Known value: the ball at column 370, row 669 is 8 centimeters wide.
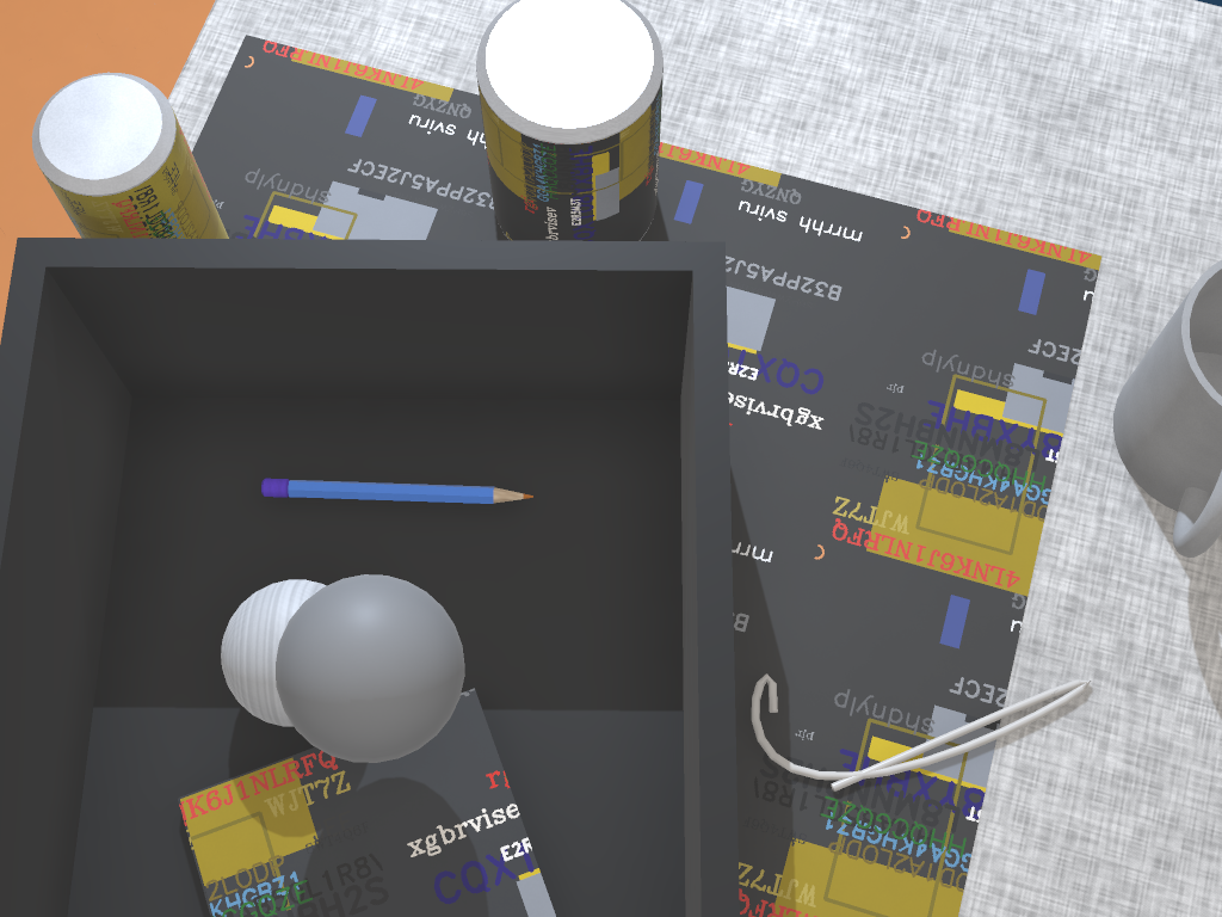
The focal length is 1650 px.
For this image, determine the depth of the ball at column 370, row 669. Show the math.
Actual span ≈ 8.0 cm (from the question)
Opposite edges: (276, 668), (464, 668)
Apparent span = 464 - 276 = 188 px
Depth = focal length × actual span / apparent span = 1650 × 8.0 / 188 = 70.2 cm
